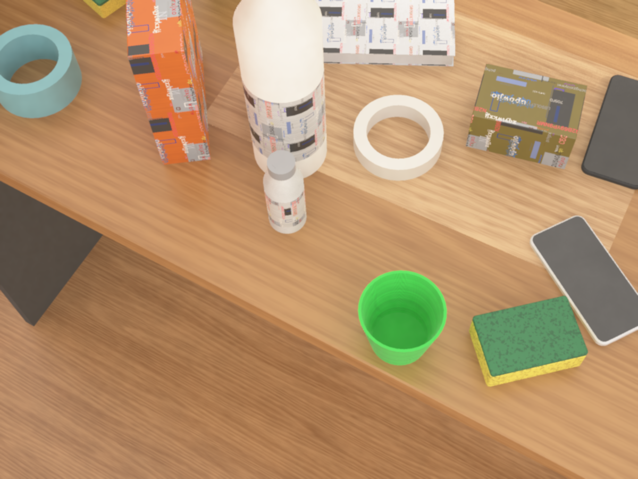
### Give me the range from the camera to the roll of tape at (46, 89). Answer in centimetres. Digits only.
111.4

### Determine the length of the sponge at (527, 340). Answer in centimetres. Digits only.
10.9

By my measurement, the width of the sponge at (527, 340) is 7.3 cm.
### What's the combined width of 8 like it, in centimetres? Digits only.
58.4

